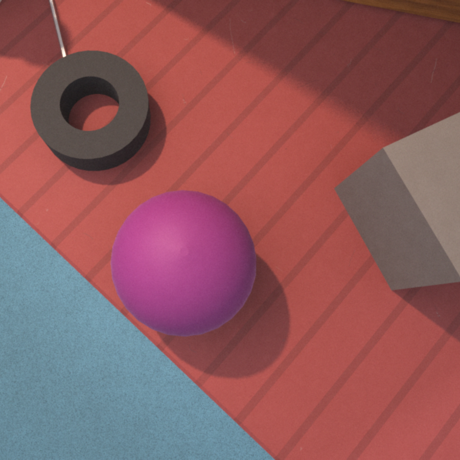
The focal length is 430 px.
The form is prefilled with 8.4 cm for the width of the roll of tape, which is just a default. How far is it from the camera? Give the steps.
Actual size ≈ 6.3 cm
Opposite edges: (32, 119), (148, 102)
Size in the image = √((148 - 32)² + (119 - 102)²) = 117 px
Distance from the camera = focal length · actual size / size in the image = 430 · 6.3 / 117 = 23.2 cm
